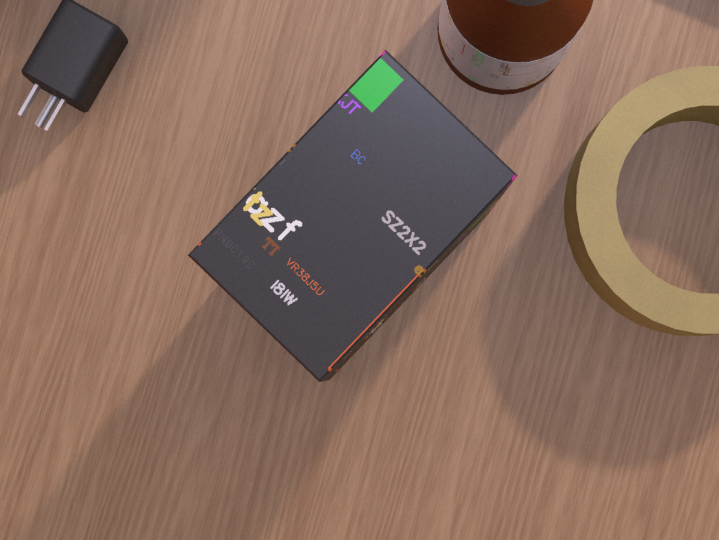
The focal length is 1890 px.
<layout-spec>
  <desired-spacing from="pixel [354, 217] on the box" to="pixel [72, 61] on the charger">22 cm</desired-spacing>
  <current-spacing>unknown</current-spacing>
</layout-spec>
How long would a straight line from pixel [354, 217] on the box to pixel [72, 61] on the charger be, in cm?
18.8 cm

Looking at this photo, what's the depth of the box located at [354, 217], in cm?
64.7 cm

